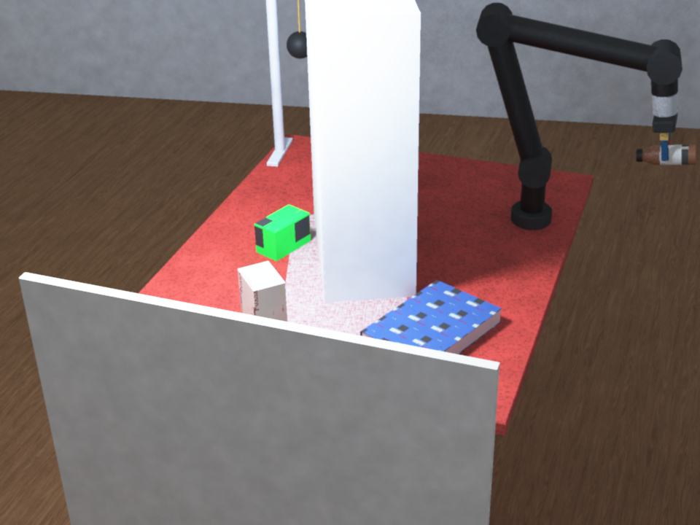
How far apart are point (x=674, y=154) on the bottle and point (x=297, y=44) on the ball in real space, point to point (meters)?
0.97
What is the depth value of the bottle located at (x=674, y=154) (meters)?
2.45
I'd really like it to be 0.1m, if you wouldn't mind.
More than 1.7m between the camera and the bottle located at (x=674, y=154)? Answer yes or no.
Yes.
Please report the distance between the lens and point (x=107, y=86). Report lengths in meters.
5.43
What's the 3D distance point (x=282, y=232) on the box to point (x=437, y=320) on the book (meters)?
0.46
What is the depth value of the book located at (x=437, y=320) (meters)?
2.23
